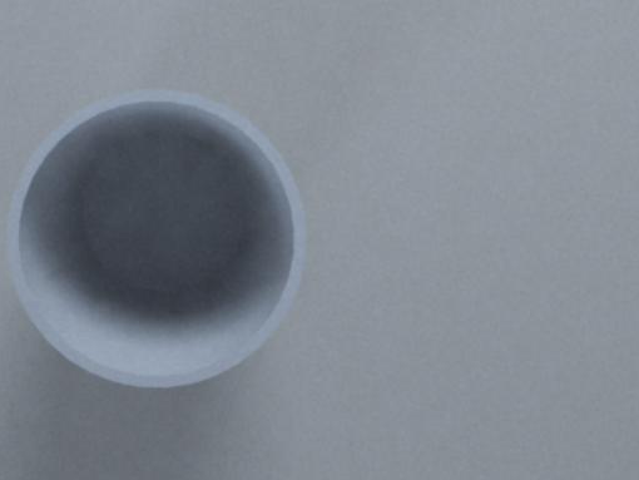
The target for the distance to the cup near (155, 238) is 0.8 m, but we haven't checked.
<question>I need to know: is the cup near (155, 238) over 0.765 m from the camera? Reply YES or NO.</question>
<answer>NO</answer>
